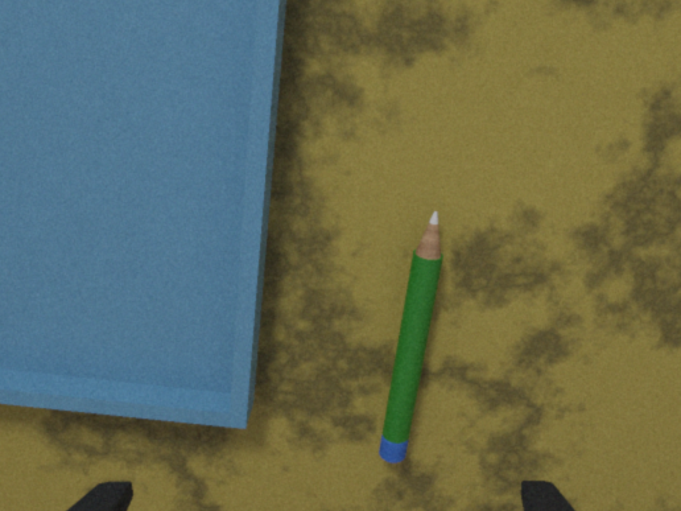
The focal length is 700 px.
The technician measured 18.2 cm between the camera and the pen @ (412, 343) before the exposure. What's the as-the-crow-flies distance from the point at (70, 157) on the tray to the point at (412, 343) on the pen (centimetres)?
It comes to 9.4 cm.
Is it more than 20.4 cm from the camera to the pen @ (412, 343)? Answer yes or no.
no
